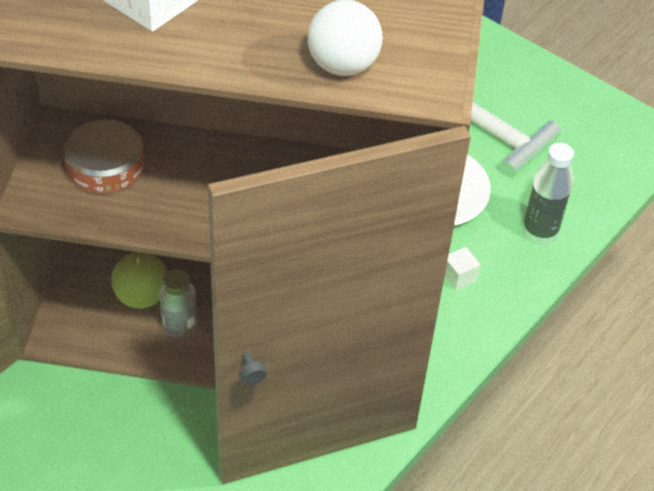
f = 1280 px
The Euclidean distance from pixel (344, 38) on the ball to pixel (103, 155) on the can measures 37.1 centimetres.
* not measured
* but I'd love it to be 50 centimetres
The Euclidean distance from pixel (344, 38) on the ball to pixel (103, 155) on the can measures 37.1 centimetres.
